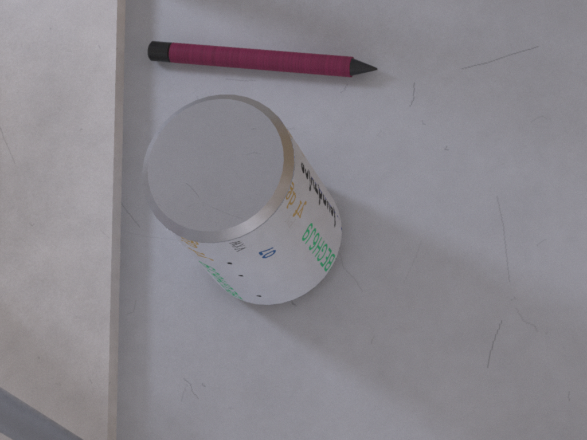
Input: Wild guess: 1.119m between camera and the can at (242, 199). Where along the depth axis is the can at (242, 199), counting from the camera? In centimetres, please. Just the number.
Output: 85.8
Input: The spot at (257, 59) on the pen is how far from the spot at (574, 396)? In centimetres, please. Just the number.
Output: 24.8
